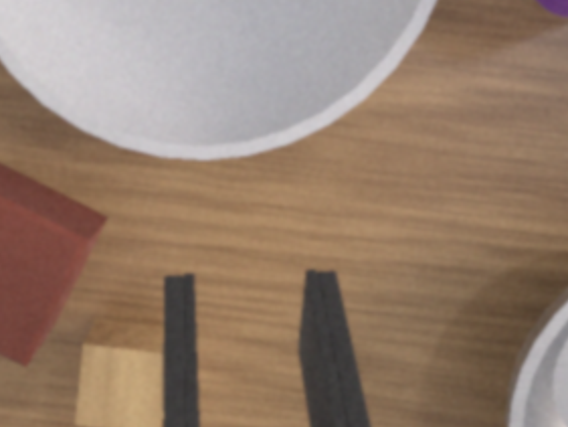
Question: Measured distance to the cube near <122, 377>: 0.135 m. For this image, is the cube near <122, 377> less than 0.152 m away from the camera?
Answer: yes

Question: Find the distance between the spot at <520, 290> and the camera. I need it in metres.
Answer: 0.153 m

